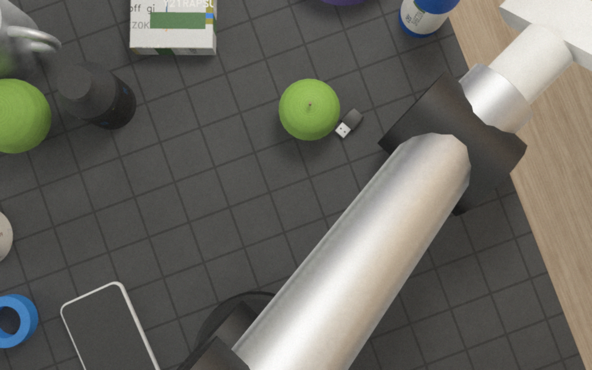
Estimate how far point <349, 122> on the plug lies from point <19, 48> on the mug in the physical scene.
33.4 cm
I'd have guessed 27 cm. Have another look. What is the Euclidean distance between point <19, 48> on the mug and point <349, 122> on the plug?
33.4 cm
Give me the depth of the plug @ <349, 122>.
64.4 cm
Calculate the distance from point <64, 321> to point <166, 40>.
30.4 cm
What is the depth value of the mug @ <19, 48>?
60.6 cm
